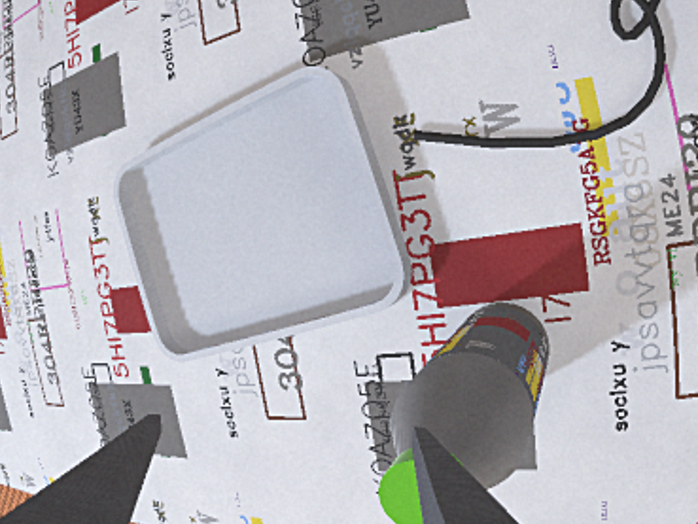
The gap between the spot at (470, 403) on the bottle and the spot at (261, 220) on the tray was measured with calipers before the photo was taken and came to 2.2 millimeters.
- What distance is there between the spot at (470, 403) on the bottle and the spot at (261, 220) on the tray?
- 2.2 millimeters can't be right. It looks like about 247 millimeters.
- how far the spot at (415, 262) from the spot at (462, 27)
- 159 millimeters.
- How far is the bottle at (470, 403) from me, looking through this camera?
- 217 millimeters.
